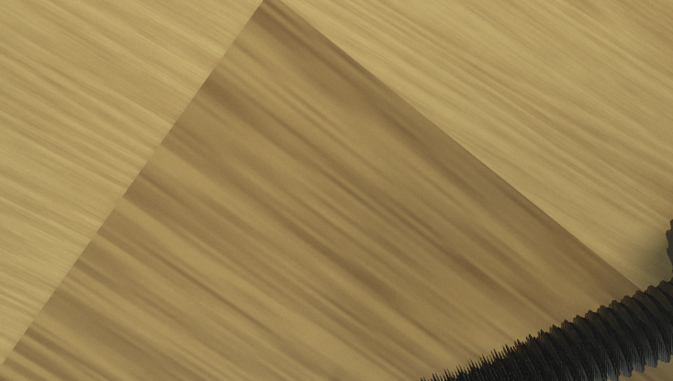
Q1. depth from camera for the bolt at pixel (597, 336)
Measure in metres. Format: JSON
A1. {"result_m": 0.16}

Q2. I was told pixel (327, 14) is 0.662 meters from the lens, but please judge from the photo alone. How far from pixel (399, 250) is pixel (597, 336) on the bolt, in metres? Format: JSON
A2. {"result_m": 0.058}

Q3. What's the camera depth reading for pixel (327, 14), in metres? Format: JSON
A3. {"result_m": 0.166}

